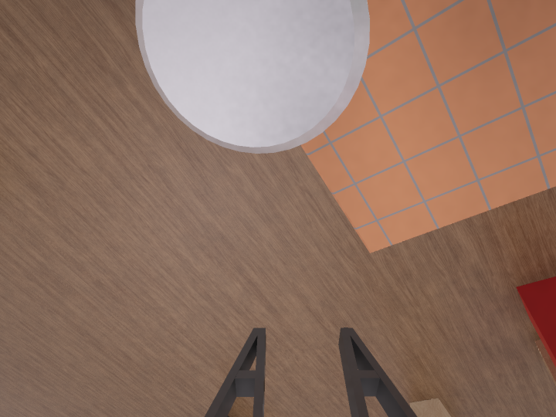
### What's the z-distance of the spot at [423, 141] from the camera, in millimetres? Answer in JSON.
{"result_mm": 225}

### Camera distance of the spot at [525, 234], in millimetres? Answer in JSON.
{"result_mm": 1282}

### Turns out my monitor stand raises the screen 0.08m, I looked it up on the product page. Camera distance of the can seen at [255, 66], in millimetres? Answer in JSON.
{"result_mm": 98}

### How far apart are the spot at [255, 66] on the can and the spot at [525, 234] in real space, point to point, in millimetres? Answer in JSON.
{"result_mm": 1497}

